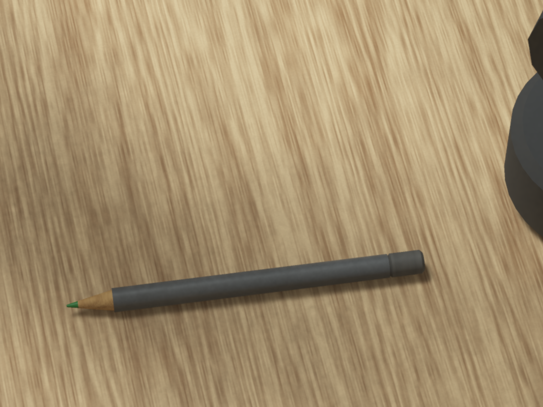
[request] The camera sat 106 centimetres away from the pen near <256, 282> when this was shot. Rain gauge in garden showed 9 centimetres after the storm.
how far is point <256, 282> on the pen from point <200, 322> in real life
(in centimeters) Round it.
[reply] 3 centimetres
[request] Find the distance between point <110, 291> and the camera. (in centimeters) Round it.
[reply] 106 centimetres
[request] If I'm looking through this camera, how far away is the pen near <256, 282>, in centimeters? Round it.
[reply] 106 centimetres
